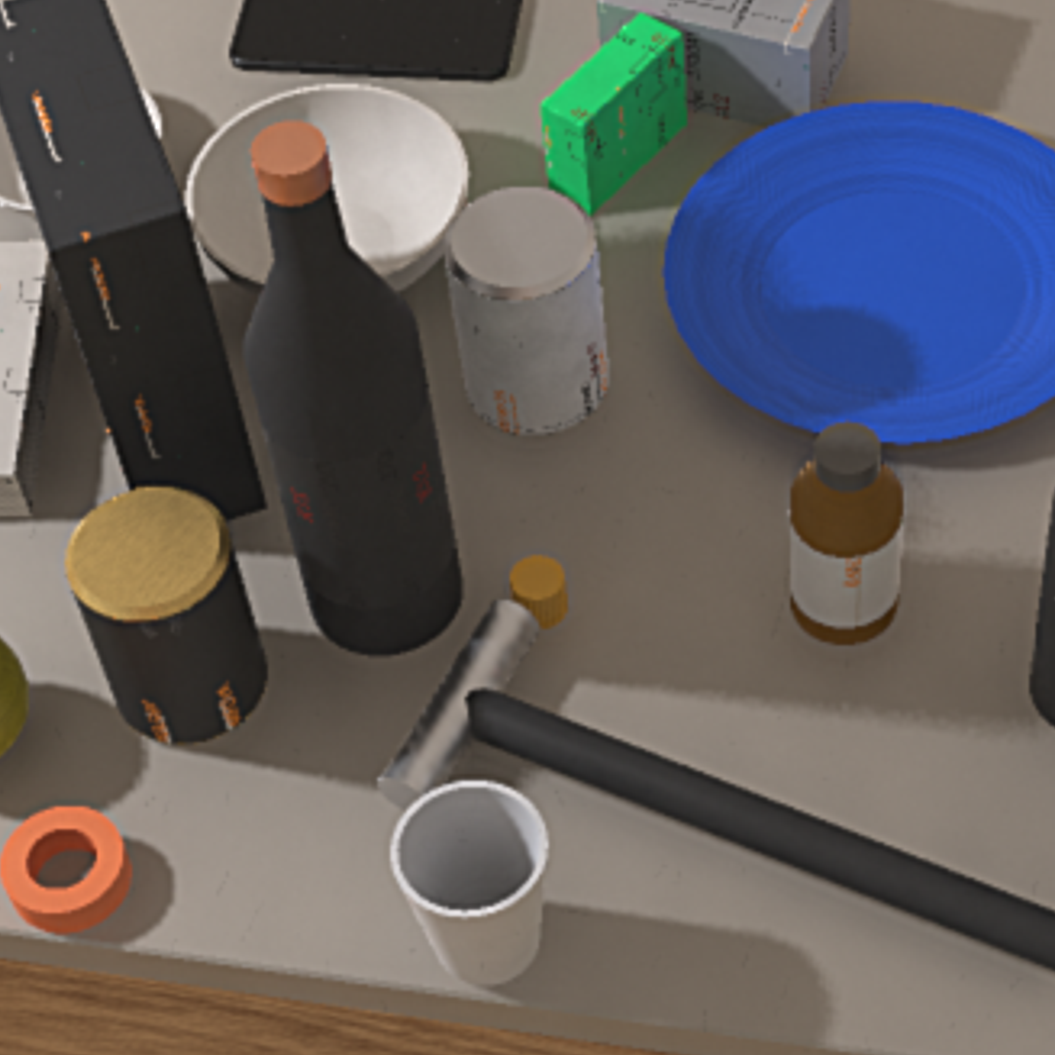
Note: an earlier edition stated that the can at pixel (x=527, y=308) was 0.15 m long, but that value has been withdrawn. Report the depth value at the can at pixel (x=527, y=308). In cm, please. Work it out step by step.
True size ~ 12.4 cm
Edge pixels: (513, 187), (540, 434)
Size in the image = sqrt((540 - 513)**2 + (434 - 187)**2) = 248 px
Focal length ~ 2670 px
Distance from the camera = focal length * true size / size in the image = 2670 * 12.4 / 248 = 133.5 cm
